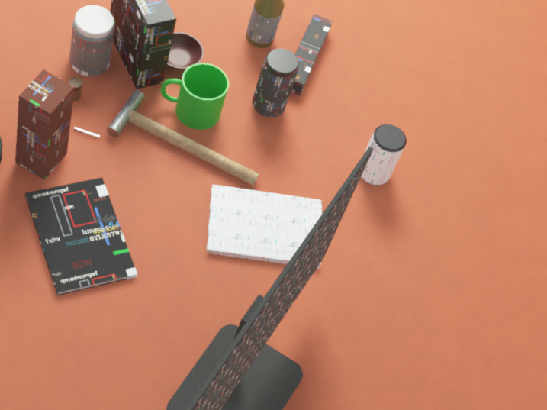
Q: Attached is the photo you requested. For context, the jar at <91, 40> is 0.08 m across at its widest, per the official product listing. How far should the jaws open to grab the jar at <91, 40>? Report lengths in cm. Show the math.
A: Actual size ≈ 8.0 cm, as given
There's nothing to calculate: the width is 8.0 cm.
